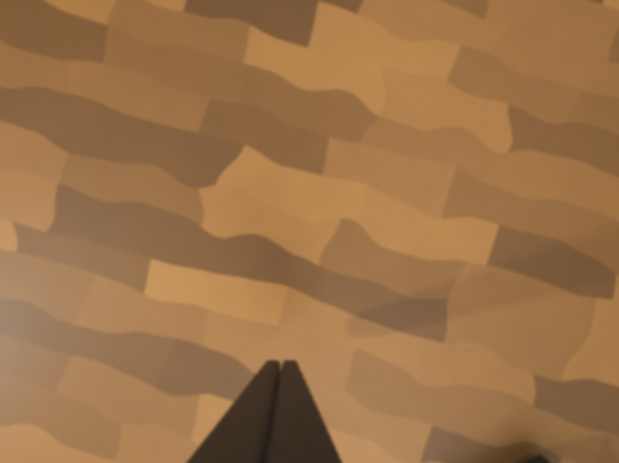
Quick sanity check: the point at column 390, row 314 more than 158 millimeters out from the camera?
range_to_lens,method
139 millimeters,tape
No
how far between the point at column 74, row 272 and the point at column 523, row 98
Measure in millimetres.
Straight line: 147 millimeters.
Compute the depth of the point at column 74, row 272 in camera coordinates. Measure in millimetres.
Depth: 135 millimeters.
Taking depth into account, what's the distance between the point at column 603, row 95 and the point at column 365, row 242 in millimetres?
Straight line: 87 millimeters.
